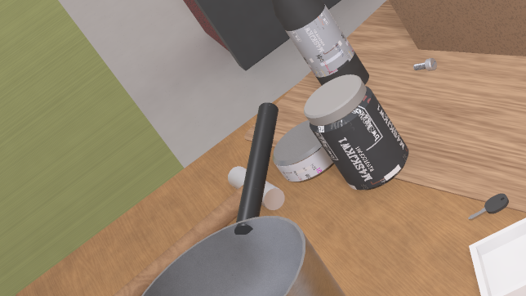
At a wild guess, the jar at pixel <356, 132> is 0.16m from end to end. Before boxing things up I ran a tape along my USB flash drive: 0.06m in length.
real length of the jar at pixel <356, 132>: 0.13m
